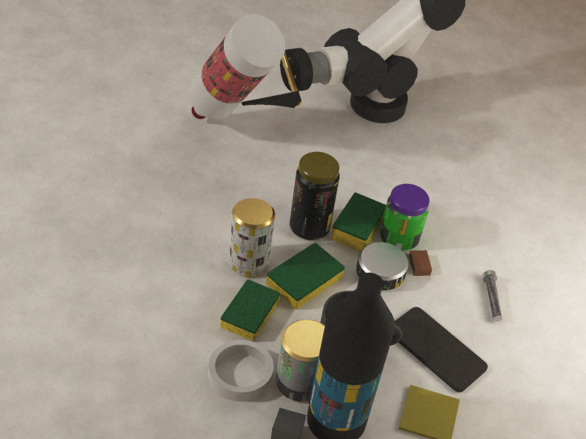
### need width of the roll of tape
The width of the roll of tape is 0.092 meters.

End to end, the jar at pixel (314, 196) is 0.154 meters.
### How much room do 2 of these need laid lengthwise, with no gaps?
That comes to 0.308 meters.

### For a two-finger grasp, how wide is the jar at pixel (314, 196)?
The jar at pixel (314, 196) measures 0.067 meters across.

